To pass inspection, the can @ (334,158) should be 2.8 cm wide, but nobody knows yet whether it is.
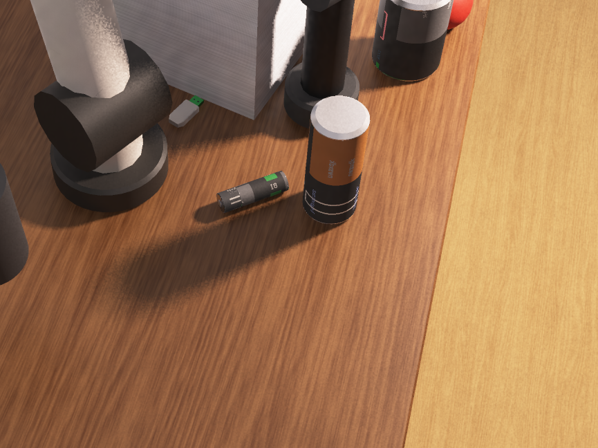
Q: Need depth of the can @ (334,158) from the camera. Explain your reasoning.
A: Actual span ≈ 5.1 cm
Edges: (307, 156), (363, 163)
Apparent span = √((363 - 307)² + (163 - 156)²) = 56 px
Focal length ≈ 1110 px
Depth = focal length × actual span / apparent span = 1110 × 5.1 / 56 = 101.1 cm
